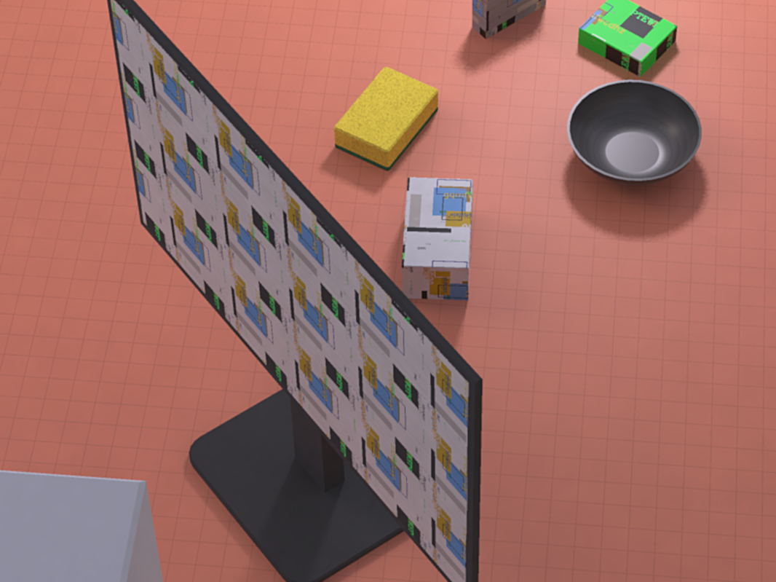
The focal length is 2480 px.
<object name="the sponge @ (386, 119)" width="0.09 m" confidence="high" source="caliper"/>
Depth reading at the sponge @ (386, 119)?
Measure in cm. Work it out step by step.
Actual size = 9.0 cm (given)
Edge pixels: (360, 97), (413, 140)
Size in the image = √((413 - 360)² + (140 - 97)²) = 68 px
Distance from the camera = focal length · actual size / size in the image = 2480 · 9.0 / 68 = 328.2 cm
